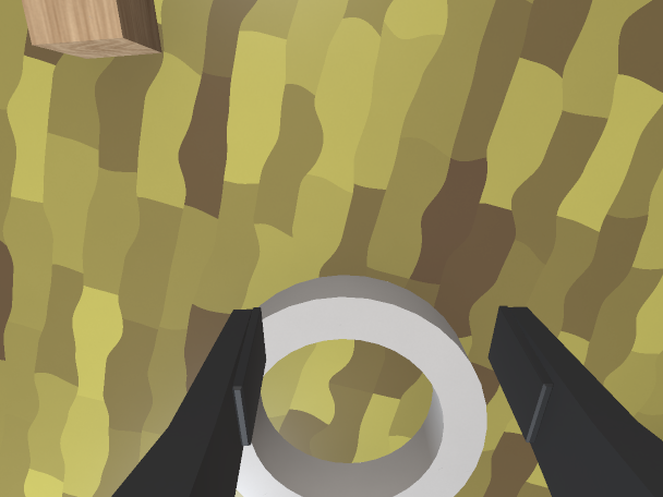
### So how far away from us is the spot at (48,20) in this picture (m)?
0.13 metres

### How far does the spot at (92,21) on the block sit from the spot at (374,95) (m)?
0.09 metres

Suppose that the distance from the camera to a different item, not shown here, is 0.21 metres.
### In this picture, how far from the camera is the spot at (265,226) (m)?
0.18 metres

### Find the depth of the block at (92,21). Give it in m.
0.13 metres

